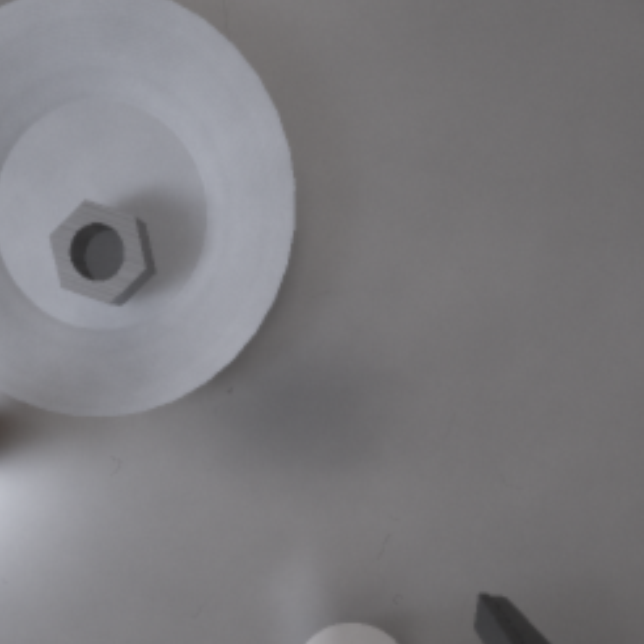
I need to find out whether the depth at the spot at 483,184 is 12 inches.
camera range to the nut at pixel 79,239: 9.6 inches.
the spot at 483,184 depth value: 10.3 inches.
